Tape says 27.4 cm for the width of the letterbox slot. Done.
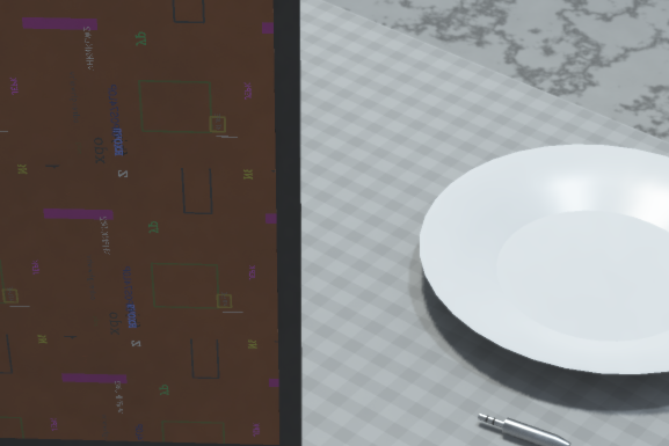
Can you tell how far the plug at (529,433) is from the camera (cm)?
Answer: 88.7 centimeters
